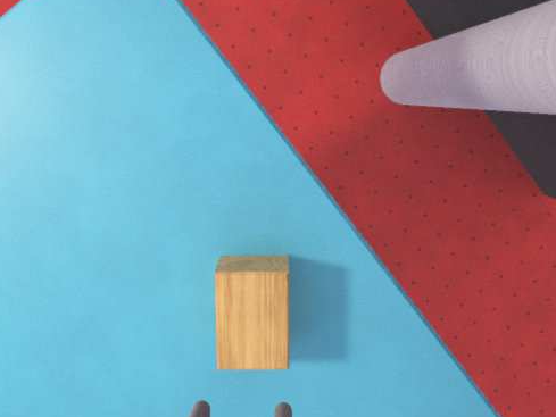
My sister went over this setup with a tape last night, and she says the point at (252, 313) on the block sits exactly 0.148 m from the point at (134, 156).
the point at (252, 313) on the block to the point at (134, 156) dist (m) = 0.148
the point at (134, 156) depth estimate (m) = 0.449
